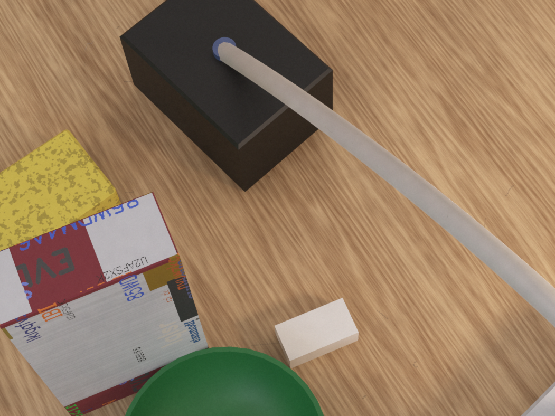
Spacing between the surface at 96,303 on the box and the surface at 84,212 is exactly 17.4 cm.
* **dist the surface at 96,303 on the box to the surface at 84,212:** 17.4 cm
